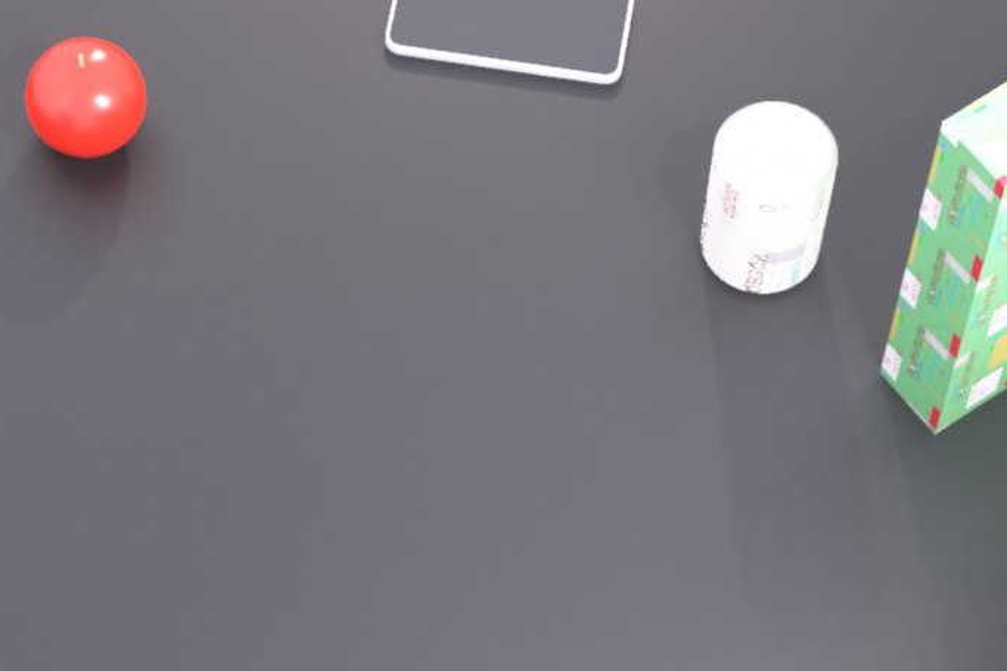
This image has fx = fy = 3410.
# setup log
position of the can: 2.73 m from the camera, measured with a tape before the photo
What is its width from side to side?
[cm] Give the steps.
Distance from the camera = 273.0 cm (as stated)
Edges: (709, 185), (826, 209)
Size in pixels = √((826 - 709)² + (209 - 185)²) = 119 px
Actual size = distance from the camera · size in pixels / focal length = 273.0 · 119 / 3410 = 9.5 cm
